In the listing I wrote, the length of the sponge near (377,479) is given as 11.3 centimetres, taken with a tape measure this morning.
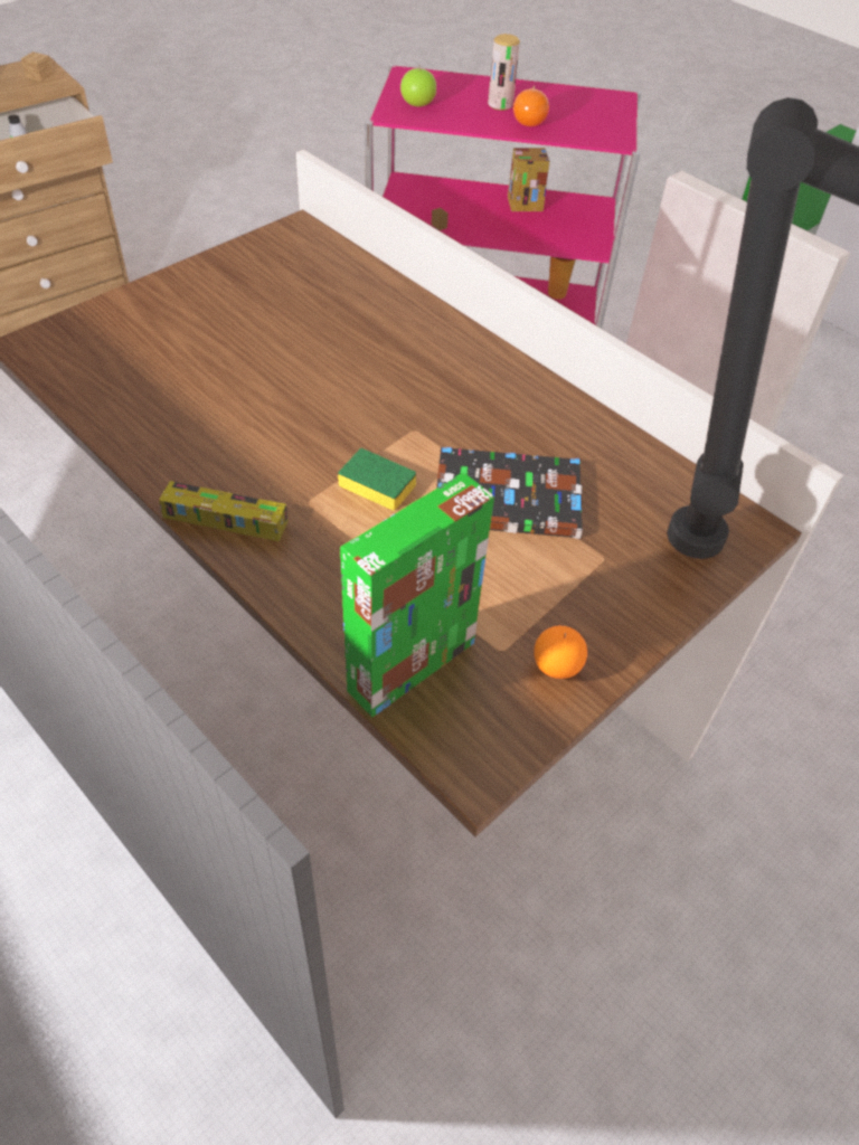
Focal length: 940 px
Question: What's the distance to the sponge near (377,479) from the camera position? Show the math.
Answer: Real size = 11.3 cm (as stated)
Edge pixels: (345, 464), (408, 492)
Size in pixels = √((408 − 345)² + (492 − 464)²) = 69 px
Depth = focal length × real size ÷ size in pixels = 940 × 11.3 ÷ 69 = 153.9 cm
